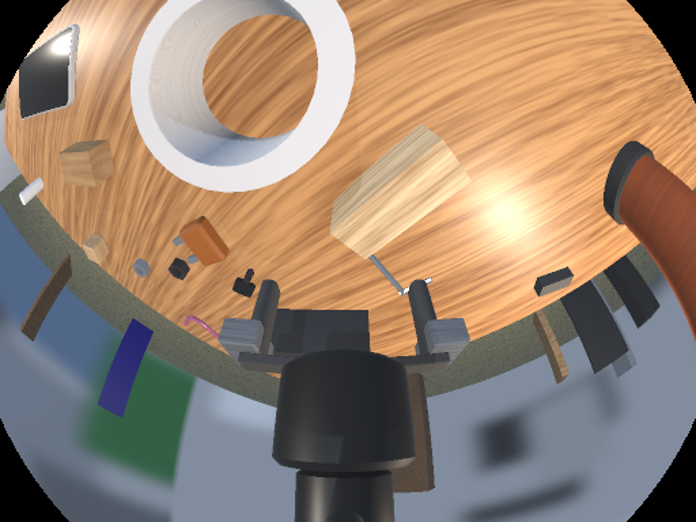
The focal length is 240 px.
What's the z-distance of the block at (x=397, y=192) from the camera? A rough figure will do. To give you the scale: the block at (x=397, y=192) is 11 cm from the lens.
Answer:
11 cm
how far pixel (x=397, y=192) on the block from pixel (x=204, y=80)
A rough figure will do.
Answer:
13 cm
